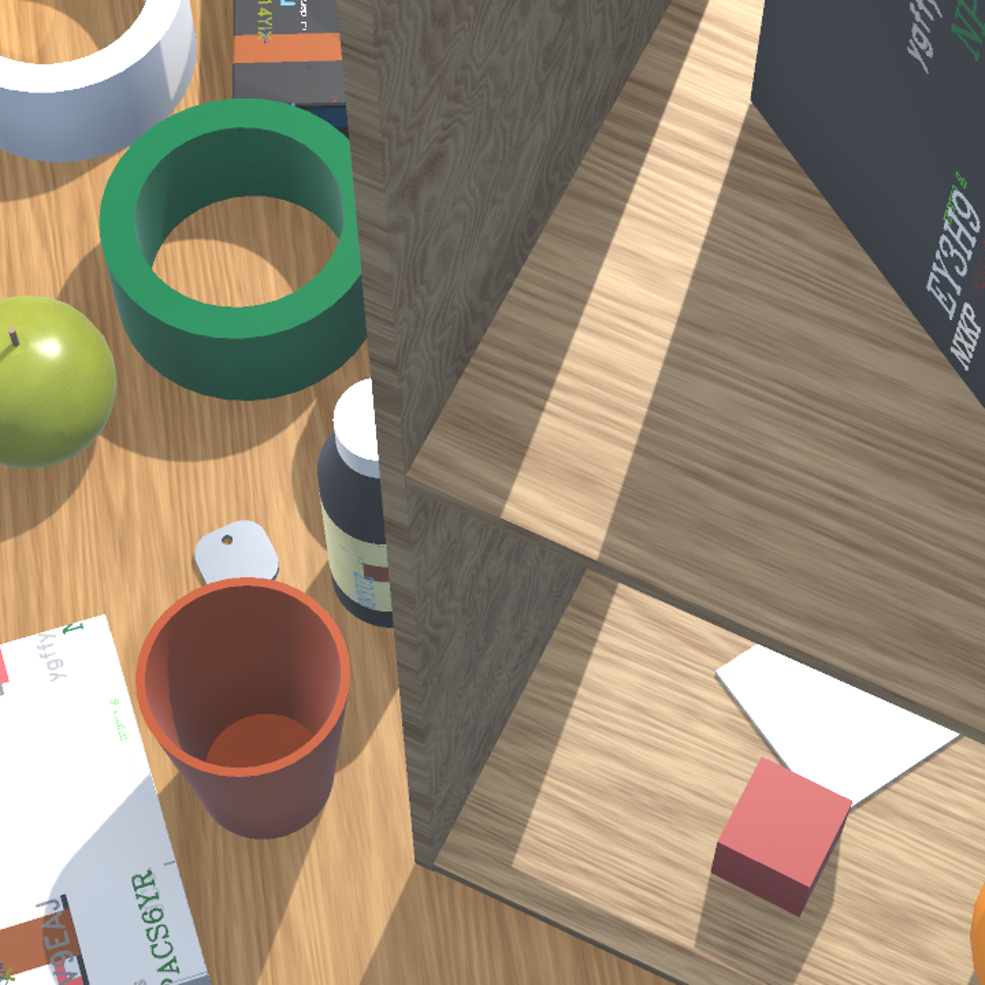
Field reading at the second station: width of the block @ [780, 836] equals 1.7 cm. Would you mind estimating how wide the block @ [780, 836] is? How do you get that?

Physical span = 1.7 cm, as given
Answer: 1.7 cm
